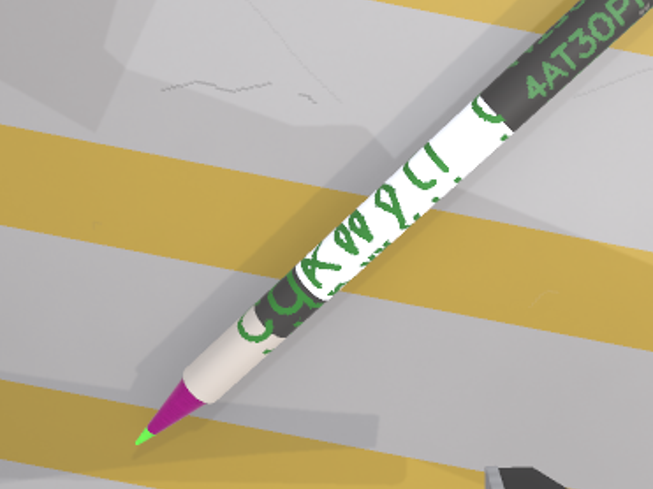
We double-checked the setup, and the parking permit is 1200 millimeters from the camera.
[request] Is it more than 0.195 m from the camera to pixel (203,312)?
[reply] No.
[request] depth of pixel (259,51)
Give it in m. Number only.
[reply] 0.114
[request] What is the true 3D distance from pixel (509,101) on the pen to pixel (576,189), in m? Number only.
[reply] 0.021
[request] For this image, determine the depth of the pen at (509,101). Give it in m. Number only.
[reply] 0.103
